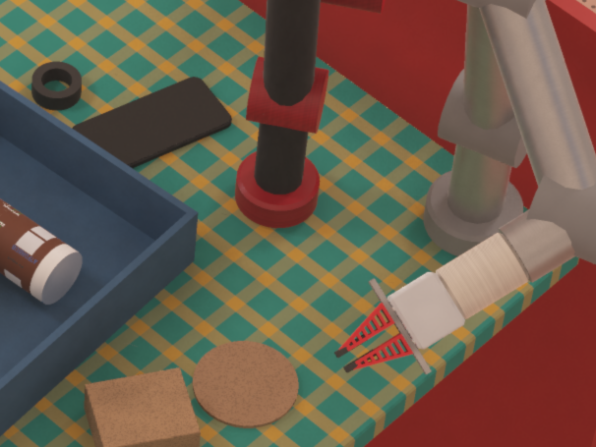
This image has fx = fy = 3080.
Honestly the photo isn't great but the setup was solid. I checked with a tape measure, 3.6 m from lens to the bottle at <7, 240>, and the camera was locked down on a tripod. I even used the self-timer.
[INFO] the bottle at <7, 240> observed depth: 3.6 m
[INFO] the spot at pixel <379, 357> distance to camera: 3.33 m
